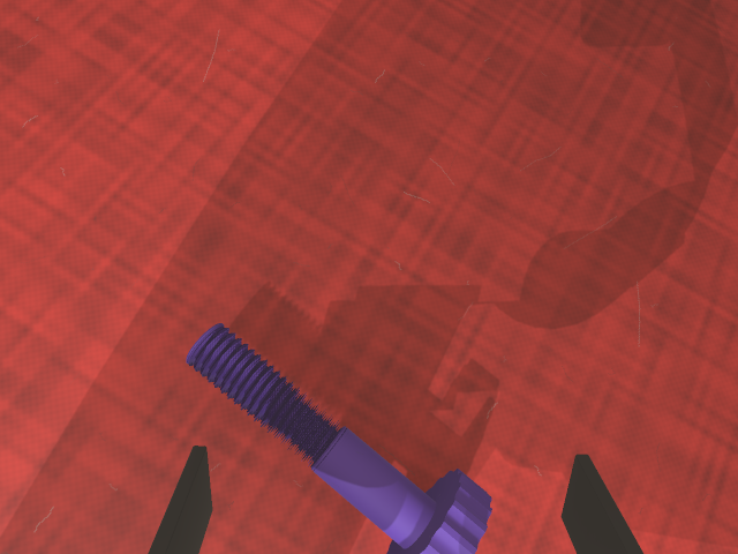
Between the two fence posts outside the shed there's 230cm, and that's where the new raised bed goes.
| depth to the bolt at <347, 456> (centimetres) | 15 |
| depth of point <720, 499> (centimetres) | 19 |
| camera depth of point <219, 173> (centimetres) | 20 |
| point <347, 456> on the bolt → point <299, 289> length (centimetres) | 6 |
